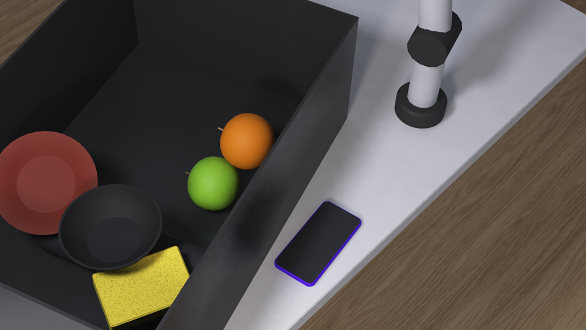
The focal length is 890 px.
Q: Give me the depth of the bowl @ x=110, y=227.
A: 1175 mm
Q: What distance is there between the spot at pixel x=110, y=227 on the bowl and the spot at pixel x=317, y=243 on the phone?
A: 308 mm
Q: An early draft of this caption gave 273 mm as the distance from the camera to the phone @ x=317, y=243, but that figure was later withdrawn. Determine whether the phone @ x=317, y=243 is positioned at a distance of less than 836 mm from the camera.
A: no
